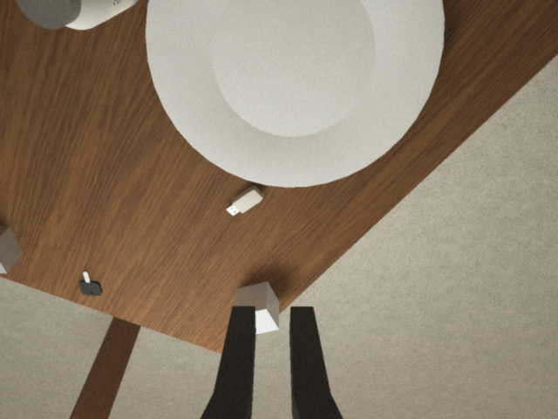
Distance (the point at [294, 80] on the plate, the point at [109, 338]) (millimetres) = 1405
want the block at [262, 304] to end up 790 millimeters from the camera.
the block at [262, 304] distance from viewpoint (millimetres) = 477
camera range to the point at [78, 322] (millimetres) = 1936
